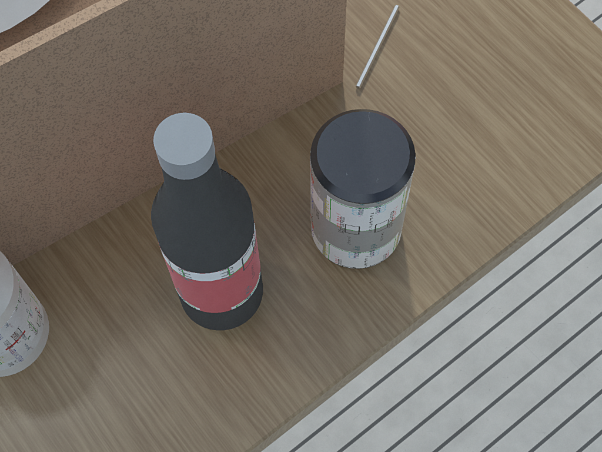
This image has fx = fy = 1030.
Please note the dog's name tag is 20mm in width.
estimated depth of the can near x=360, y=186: 632mm
